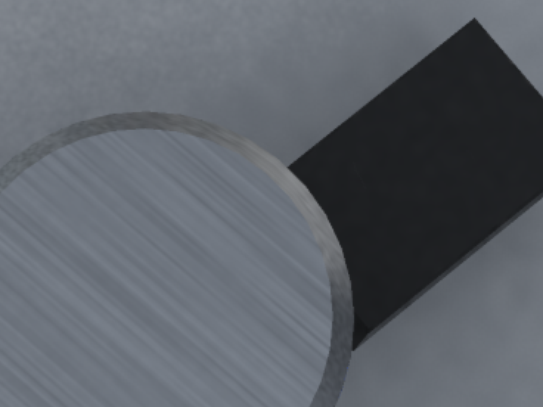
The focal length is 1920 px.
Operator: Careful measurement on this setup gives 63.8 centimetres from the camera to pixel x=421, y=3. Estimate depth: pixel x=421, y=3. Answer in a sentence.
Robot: The stated value is 63.8 centimetres.
